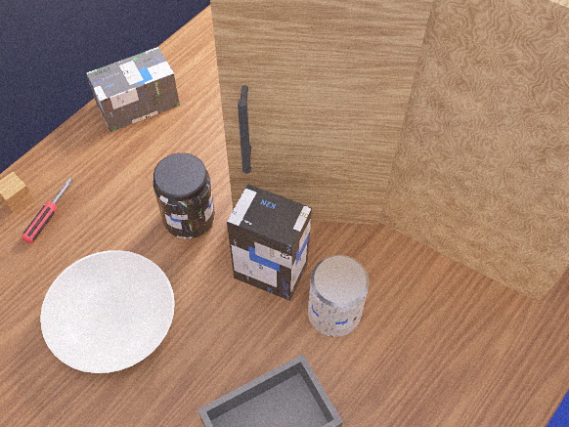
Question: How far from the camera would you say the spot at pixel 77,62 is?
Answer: 143.3cm

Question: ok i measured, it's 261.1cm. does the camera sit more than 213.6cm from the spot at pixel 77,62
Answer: Yes

